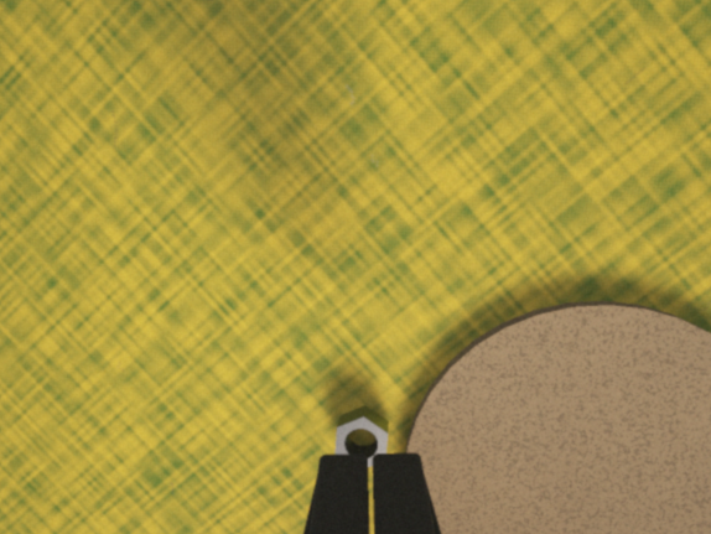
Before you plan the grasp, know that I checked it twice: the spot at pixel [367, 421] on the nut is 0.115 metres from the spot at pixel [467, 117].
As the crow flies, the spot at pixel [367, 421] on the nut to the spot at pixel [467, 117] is 0.115 metres.
